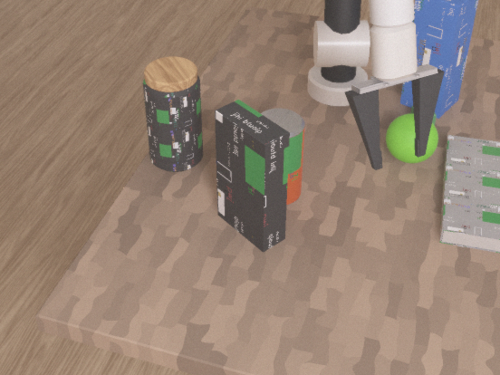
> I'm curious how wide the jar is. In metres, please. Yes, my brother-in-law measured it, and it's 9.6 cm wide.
0.096 metres, as you mentioned.
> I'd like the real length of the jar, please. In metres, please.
It's 0.211 metres long.
